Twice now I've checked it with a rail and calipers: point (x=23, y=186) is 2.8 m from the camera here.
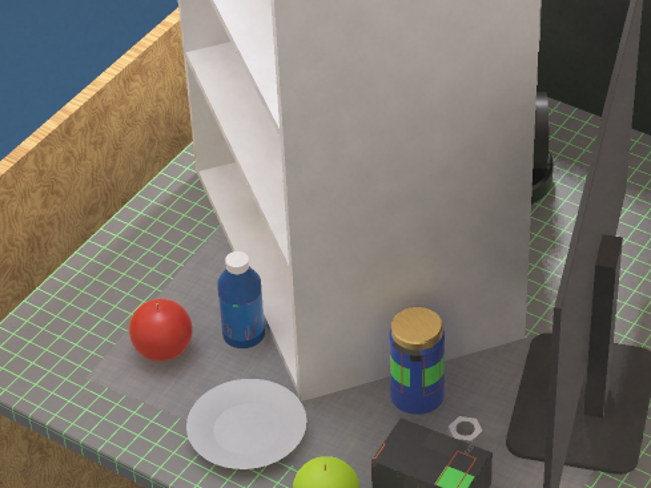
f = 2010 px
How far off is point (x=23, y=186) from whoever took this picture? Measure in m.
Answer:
2.8
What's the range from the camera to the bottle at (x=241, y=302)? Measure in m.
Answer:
2.63
